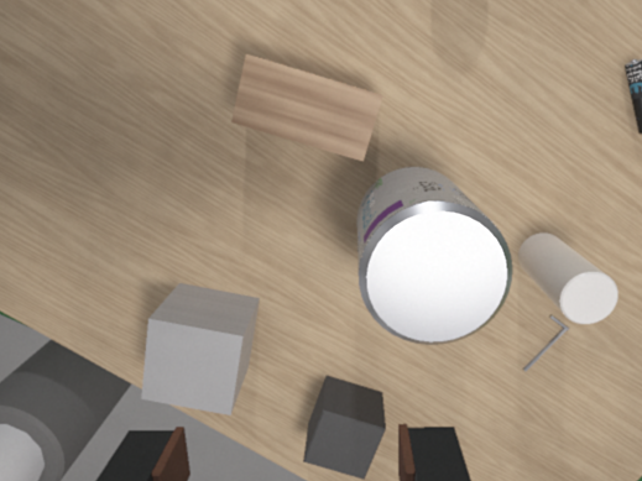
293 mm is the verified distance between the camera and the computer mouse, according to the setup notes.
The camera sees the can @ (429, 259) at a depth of 236 mm.
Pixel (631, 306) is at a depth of 353 mm.
